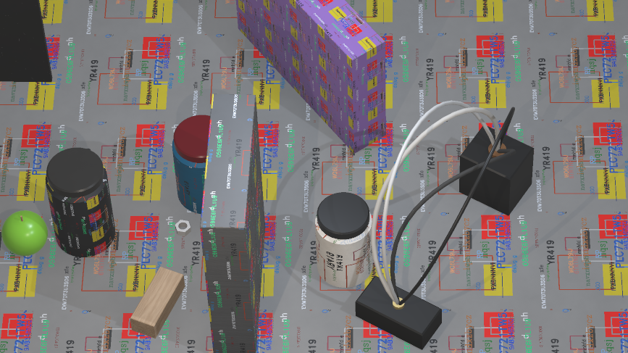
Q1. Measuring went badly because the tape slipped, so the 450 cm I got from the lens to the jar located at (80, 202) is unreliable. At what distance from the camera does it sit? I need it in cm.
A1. 348 centimeters.

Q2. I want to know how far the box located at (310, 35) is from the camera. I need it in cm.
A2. 360 centimeters.

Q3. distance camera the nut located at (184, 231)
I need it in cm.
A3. 360 centimeters.

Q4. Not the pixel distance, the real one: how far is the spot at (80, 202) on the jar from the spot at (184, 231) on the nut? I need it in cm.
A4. 18 centimeters.

